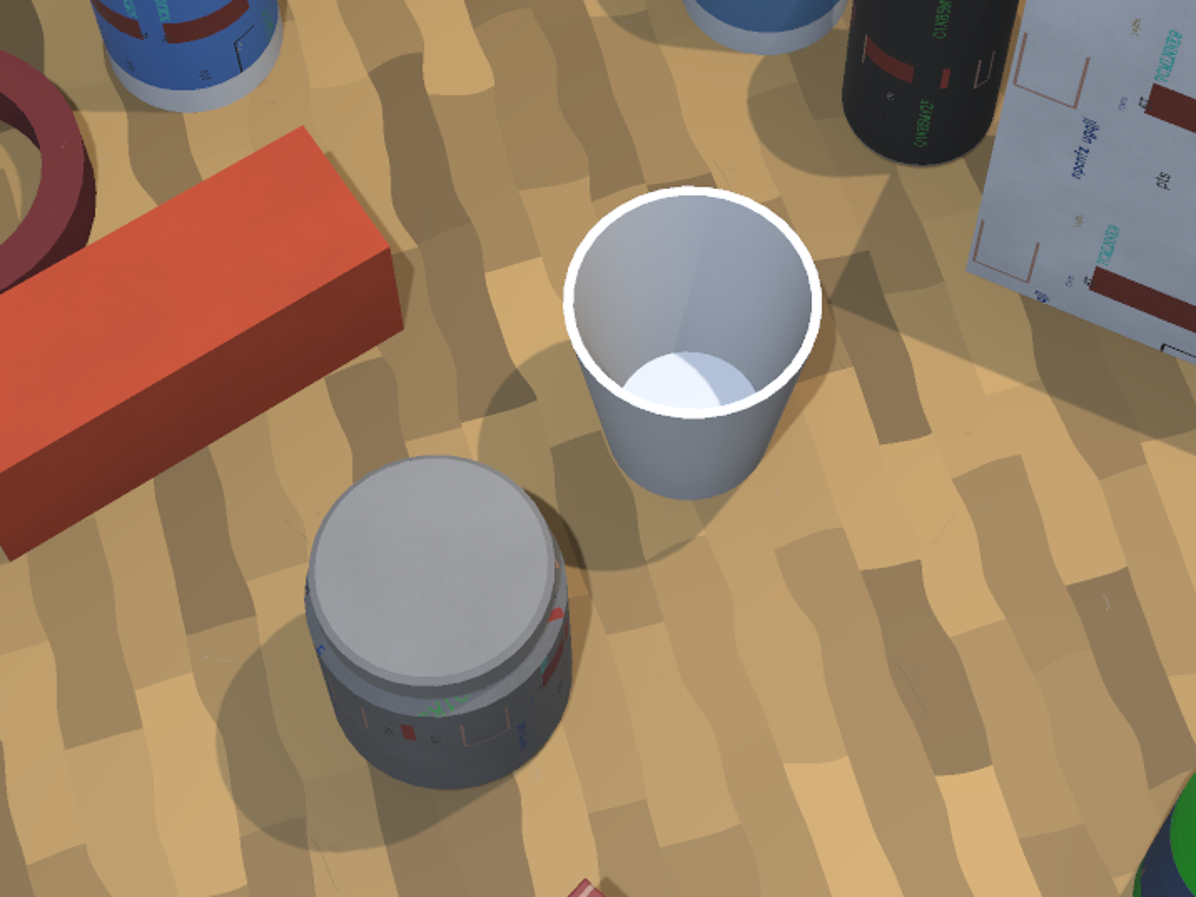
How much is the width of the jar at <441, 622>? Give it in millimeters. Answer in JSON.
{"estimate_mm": 73}
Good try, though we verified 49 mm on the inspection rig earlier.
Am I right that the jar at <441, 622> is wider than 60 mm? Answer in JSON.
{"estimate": false}
